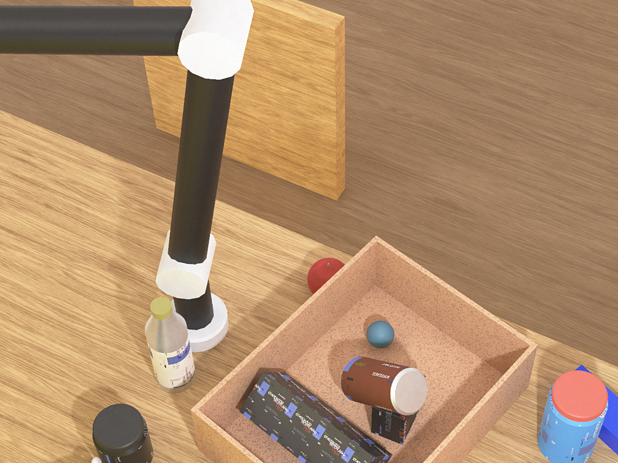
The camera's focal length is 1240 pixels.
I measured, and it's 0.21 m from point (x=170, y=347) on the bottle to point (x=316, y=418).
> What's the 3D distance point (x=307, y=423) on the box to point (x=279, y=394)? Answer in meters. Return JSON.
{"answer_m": 0.05}
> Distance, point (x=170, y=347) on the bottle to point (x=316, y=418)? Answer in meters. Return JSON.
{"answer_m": 0.21}
